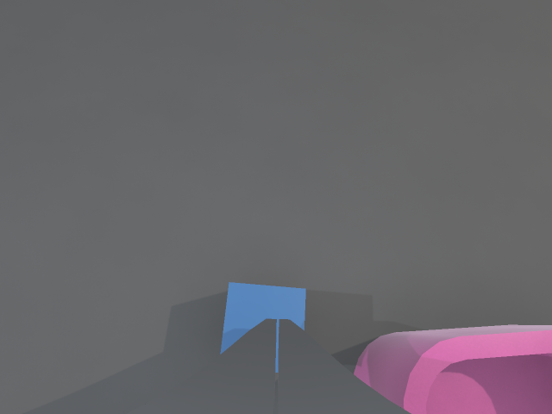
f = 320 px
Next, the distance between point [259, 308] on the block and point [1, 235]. About 14.4 cm
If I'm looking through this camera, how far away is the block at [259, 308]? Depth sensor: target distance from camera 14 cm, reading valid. 14 cm
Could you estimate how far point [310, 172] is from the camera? About 20.3 cm
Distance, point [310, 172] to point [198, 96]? About 9.1 cm
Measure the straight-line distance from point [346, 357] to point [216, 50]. About 21.5 cm
